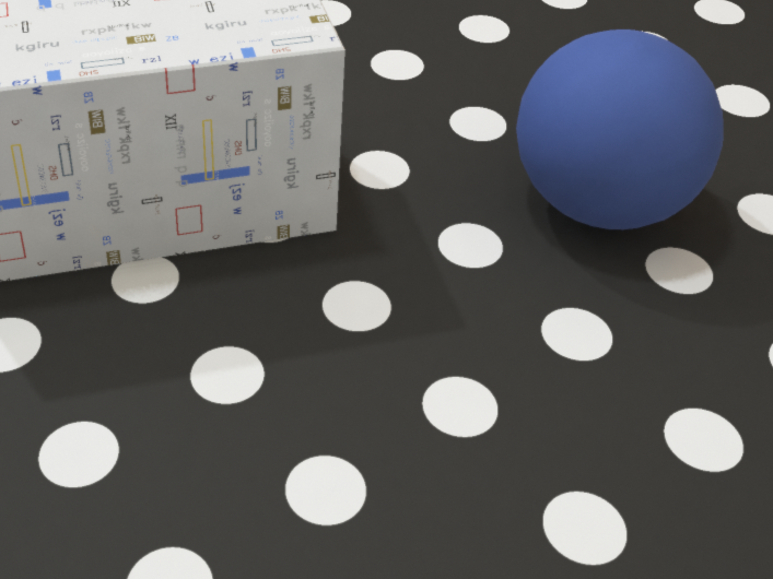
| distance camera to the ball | 34.3 centimeters |
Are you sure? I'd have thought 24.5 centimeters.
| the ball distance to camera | 34.3 centimeters |
